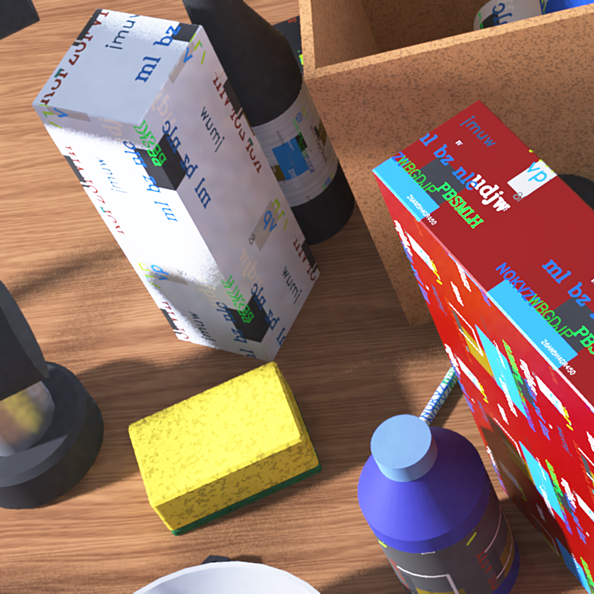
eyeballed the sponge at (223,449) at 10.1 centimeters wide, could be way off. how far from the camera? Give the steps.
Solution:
Real size ≈ 9.5 cm
Edge pixels: (145, 484), (301, 414)
Size in pixels = √((301 - 145)² + (484 - 414)²) = 171 px
Focal length ≈ 1700 px
Distance = focal length · real size / size in pixels = 1700 · 9.5 / 171 = 94.4 cm
